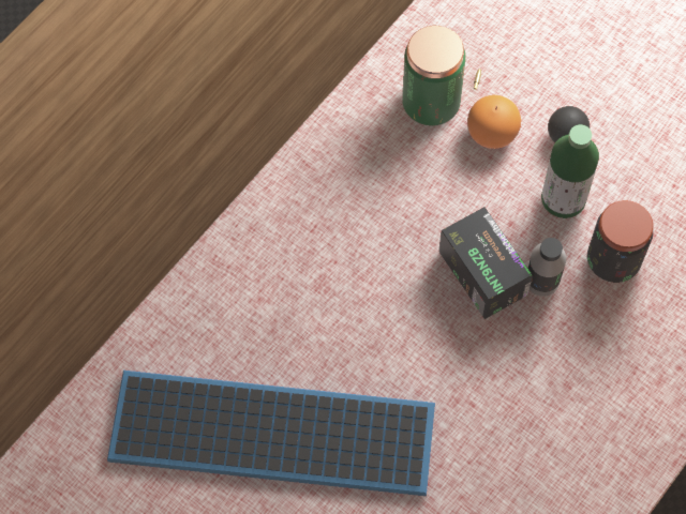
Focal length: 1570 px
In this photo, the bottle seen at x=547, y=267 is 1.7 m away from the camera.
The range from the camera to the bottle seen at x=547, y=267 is 1.7 m.
